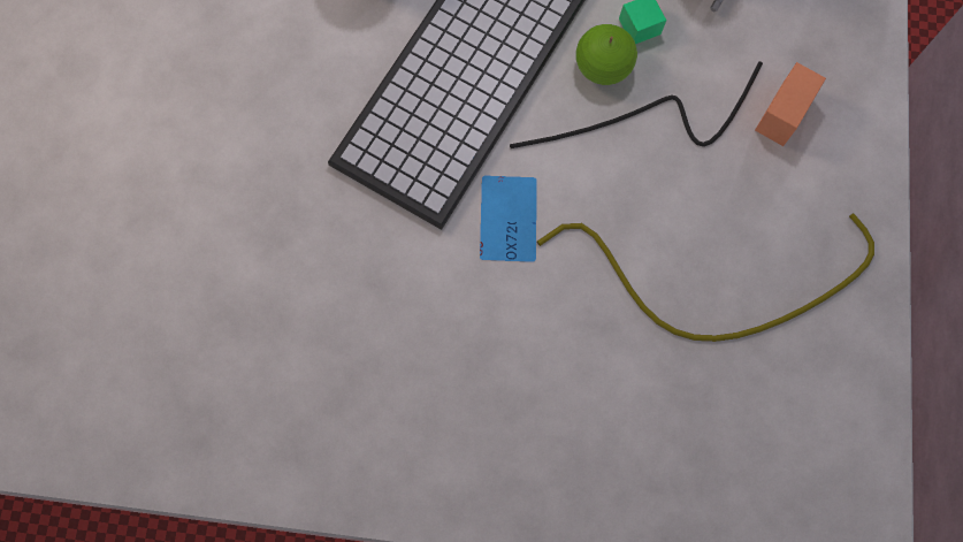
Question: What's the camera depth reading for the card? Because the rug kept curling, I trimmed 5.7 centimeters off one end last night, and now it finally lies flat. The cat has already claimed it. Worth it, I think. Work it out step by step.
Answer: Real size ~ 5.2 cm
Endpoints: (481, 218), (535, 219)
Apparent size = sqrt((535 - 481)**2 + (219 - 218)**2) = 54 px
Focal length ~ 1220 px
Depth = focal length * real size / apparent size = 1220 * 5.2 / 54 = 117.5 cm
